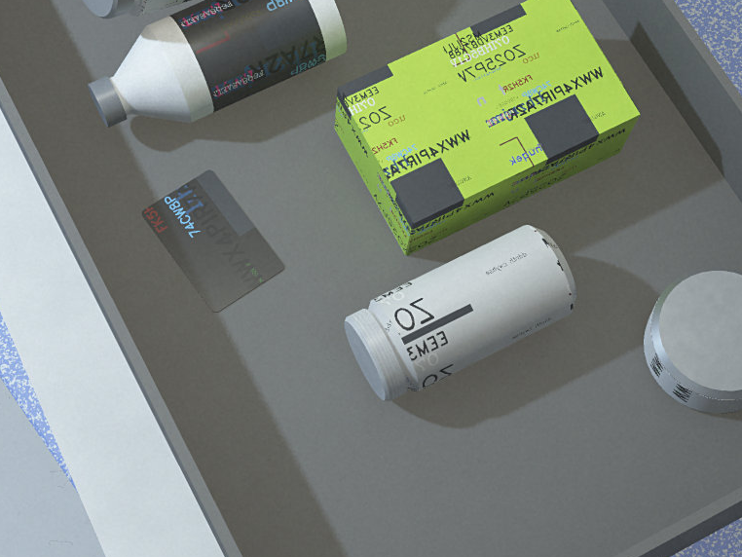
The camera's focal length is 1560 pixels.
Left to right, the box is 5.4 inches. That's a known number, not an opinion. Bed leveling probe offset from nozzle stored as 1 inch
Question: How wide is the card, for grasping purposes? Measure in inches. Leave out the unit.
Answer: 2.6

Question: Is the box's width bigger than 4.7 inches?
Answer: Yes.

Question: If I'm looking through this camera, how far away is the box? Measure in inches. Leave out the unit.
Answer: 45.8

